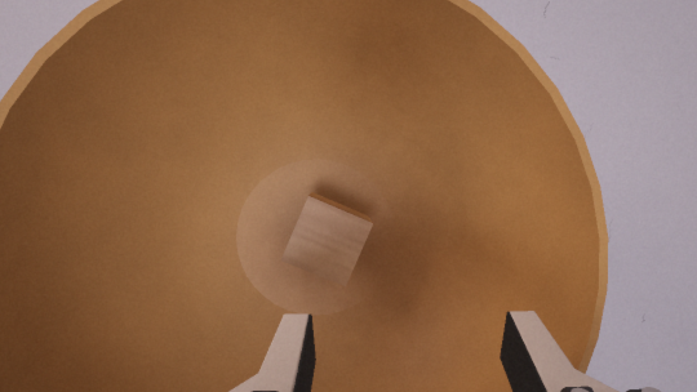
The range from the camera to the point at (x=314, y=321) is 206 mm.
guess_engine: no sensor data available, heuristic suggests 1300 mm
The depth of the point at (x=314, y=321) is 206 mm.
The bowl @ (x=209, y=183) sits 195 mm from the camera.
